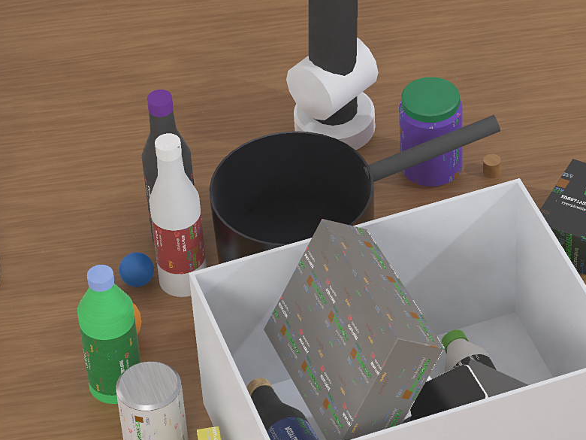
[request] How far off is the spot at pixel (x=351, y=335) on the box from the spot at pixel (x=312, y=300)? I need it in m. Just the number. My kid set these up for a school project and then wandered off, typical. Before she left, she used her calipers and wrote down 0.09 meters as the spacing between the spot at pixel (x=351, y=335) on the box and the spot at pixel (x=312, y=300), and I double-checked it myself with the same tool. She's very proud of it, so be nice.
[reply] 0.09
